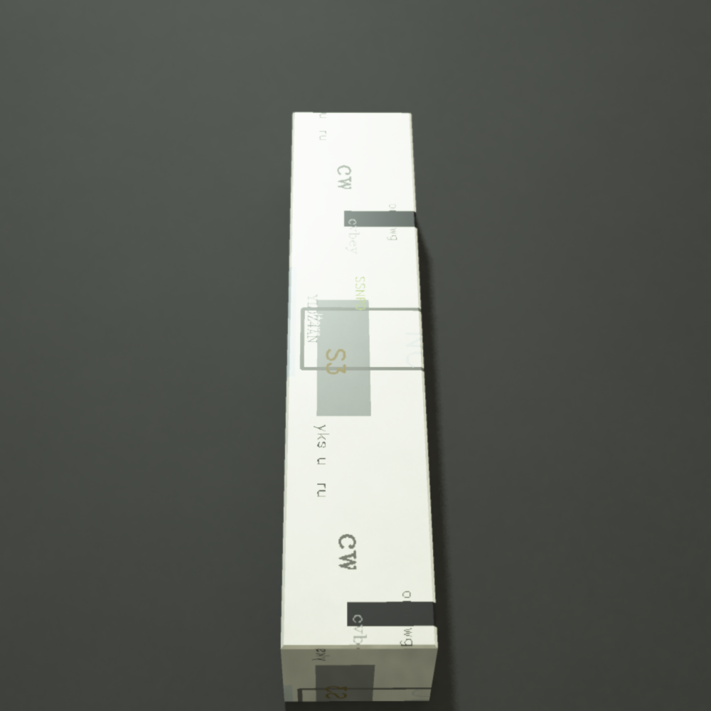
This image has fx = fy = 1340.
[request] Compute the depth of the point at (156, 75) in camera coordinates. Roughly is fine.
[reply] About 52 cm
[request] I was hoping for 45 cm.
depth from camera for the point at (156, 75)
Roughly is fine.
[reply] About 52 cm
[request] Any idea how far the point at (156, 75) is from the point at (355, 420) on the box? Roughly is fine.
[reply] About 20 cm
